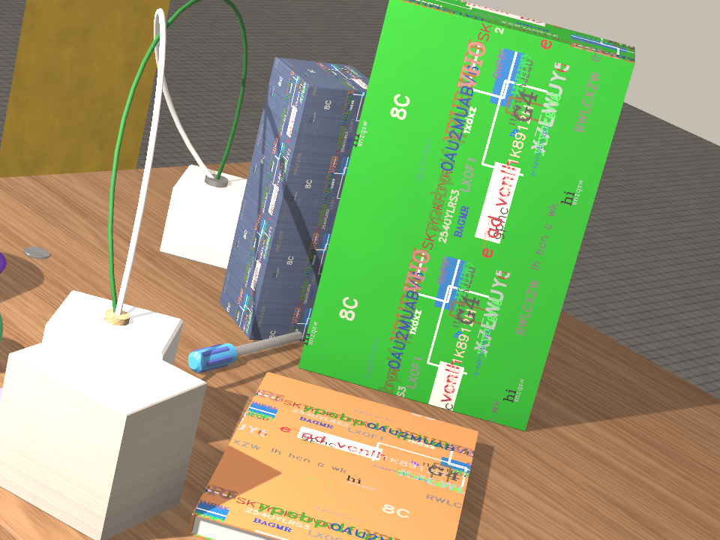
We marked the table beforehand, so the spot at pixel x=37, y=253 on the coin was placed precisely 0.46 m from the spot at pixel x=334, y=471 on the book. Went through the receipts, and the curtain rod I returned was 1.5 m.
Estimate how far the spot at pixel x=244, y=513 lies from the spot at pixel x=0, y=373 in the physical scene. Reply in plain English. I get 0.28 m.
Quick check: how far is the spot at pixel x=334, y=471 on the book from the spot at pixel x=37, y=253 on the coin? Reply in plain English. I get 0.46 m.
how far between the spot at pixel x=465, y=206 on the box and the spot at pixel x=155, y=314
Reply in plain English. It comes to 0.29 m.
